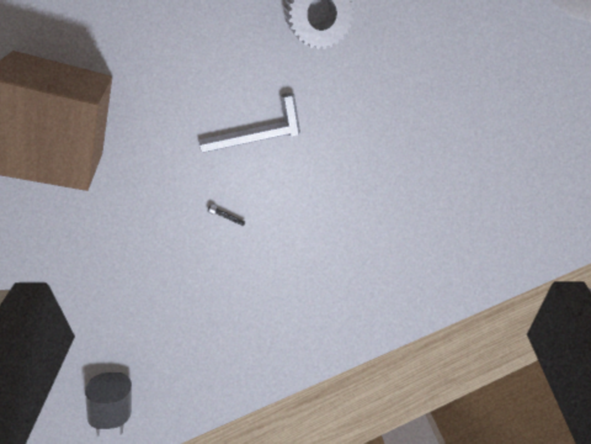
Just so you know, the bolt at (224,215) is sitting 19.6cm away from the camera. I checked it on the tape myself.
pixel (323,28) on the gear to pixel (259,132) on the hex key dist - 4.4cm.
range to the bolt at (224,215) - 19.6cm.
